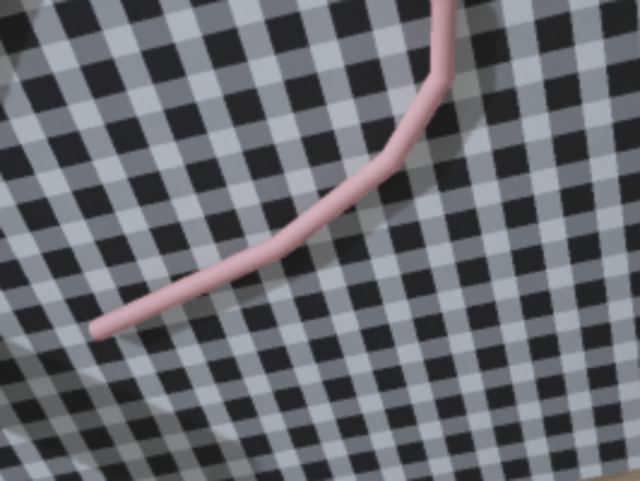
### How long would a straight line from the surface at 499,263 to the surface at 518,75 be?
approx 4.9cm

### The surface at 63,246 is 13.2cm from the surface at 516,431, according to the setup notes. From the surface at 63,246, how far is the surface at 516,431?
13.2cm

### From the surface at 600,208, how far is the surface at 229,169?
It comes to 8.9cm.

